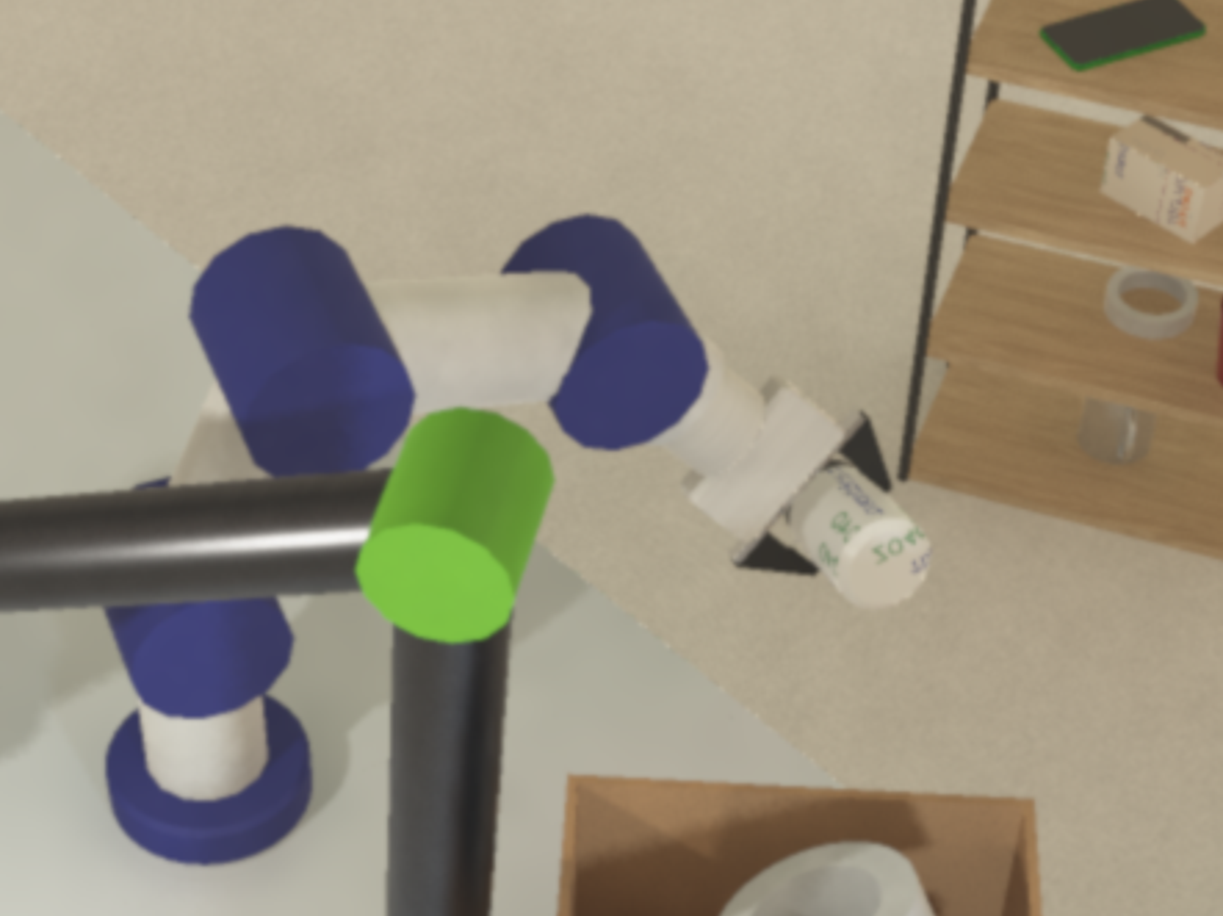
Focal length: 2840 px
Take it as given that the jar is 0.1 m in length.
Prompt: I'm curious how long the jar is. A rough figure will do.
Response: 0.1 m.

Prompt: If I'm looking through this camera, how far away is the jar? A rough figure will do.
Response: Approximately 1.8 m.

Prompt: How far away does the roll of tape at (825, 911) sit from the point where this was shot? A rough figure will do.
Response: Approximately 1.6 m.

